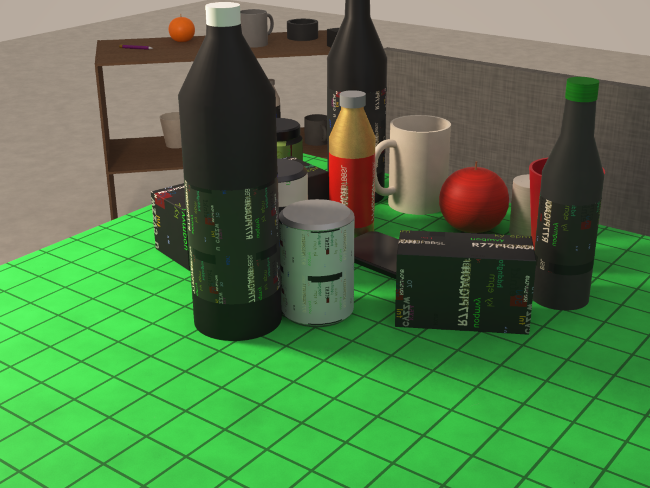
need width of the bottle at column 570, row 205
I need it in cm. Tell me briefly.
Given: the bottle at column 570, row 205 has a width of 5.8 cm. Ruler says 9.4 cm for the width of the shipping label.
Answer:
5.8 cm wide.
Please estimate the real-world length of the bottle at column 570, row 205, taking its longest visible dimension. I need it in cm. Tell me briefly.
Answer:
23.4 cm.
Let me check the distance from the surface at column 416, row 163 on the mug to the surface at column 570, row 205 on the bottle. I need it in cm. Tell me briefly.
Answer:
28.9 cm
